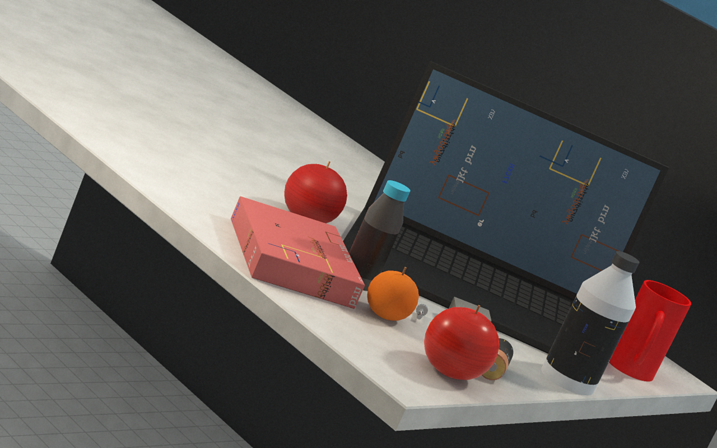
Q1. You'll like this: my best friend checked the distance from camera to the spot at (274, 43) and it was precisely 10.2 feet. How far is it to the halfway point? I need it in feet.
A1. It works out to 5.1 feet.

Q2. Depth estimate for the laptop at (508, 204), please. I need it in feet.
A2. Relative to the camera, the laptop at (508, 204) sits at a depth of 7.7 feet.

